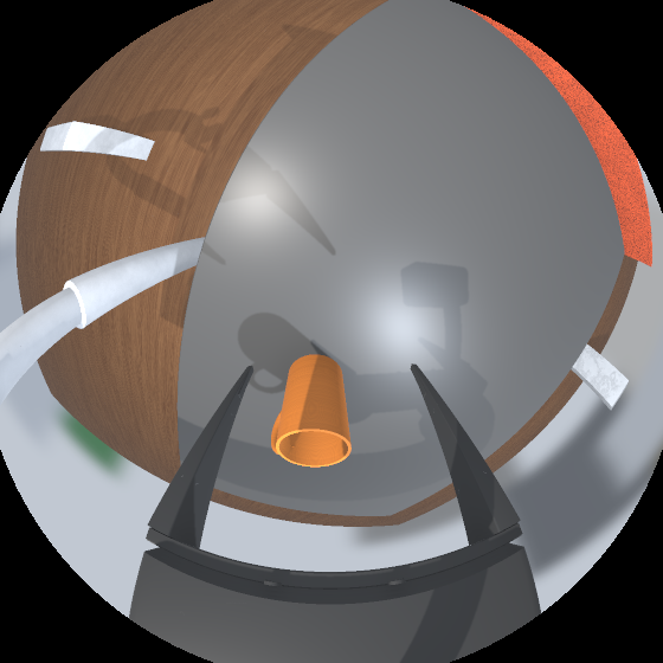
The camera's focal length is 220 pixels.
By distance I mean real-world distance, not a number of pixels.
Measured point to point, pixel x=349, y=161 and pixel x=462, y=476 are 24 cm apart.
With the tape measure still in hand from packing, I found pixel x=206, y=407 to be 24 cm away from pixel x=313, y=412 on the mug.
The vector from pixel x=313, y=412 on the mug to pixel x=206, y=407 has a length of 24 cm.
